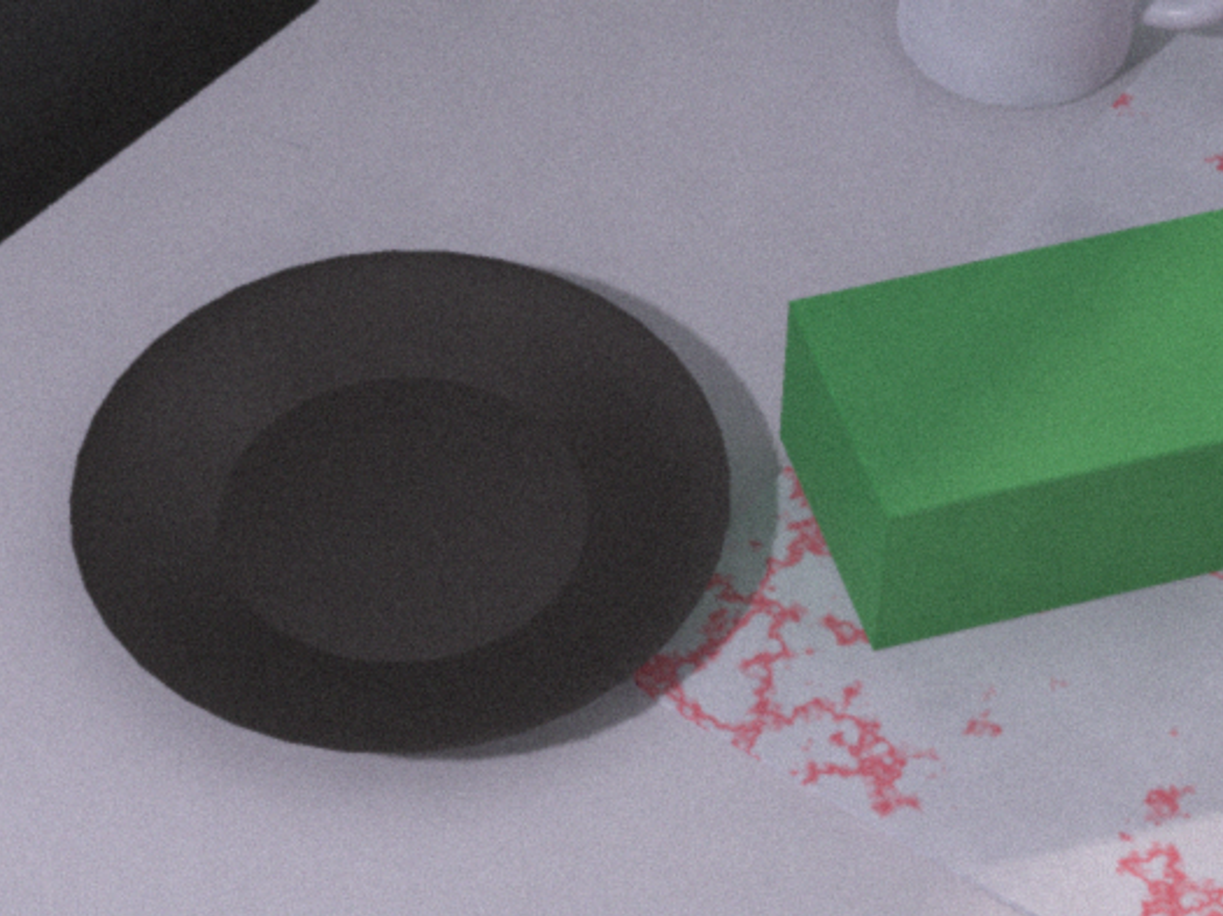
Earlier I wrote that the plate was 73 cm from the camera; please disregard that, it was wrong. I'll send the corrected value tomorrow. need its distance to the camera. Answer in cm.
93.5 centimetres.
